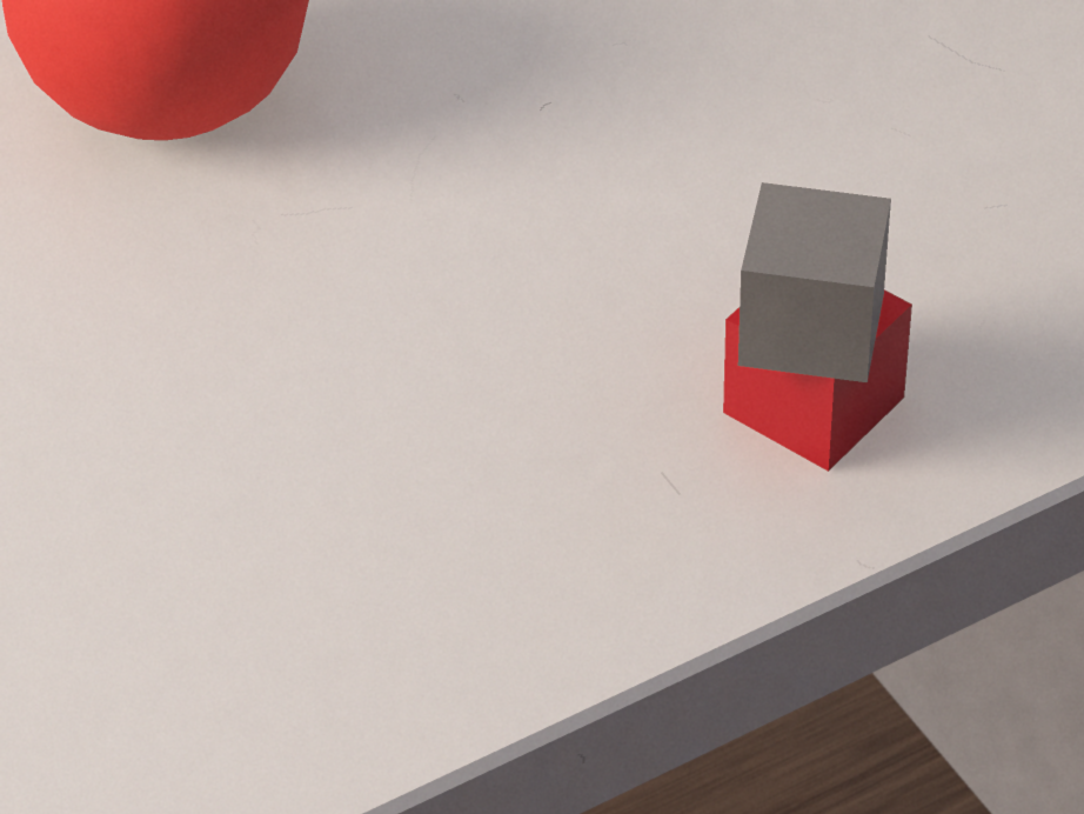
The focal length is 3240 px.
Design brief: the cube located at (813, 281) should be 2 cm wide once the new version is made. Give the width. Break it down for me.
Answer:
Distance ≈ 61.4 cm
Edges: (740, 273), (883, 291)
Size in pixels = √((883 - 740)² + (291 - 273)²) = 144 px
Physical size = distance × size in pixels / focal length = 61.4 × 144 / 3240 = 2.7 cm
